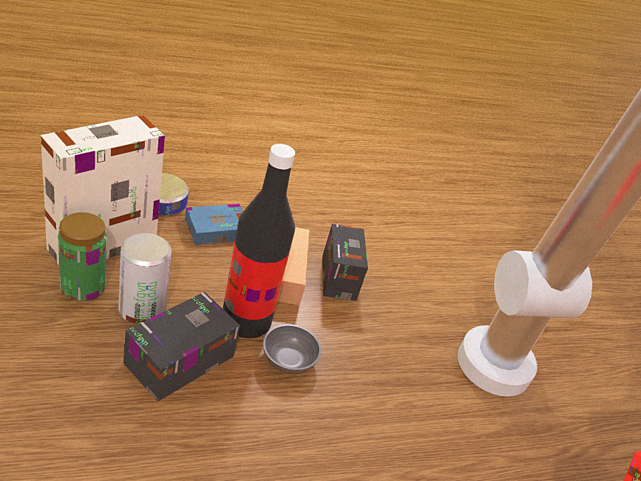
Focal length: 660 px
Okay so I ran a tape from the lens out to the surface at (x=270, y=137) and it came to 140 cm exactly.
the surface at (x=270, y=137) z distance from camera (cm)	140
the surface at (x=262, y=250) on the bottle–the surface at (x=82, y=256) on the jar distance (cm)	25
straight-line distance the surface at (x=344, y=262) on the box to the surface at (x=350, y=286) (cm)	5
